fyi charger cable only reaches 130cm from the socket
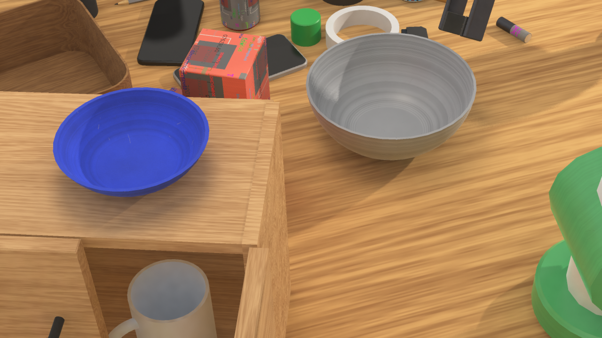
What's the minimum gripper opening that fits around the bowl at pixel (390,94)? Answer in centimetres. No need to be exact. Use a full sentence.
The bowl at pixel (390,94) measures 19cm across.

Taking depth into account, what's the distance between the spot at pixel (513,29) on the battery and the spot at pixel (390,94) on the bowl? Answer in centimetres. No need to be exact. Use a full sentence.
The Euclidean distance from the spot at pixel (513,29) on the battery to the spot at pixel (390,94) on the bowl measures 21cm.

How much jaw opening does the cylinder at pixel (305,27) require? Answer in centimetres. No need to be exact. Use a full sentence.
The cylinder at pixel (305,27) measures 4cm across.

